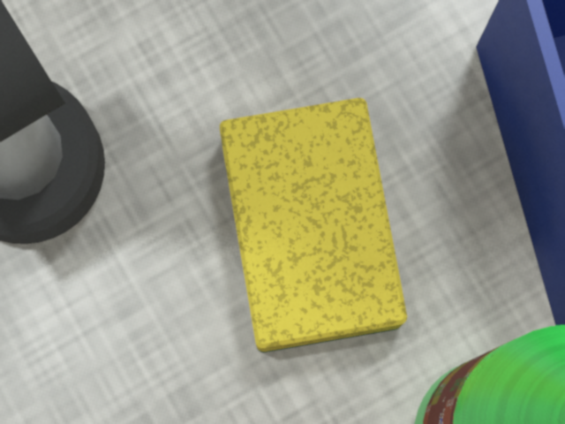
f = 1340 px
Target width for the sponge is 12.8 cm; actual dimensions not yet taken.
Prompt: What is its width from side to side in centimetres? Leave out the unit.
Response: 7.3

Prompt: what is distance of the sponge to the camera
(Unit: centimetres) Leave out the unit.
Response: 64.5

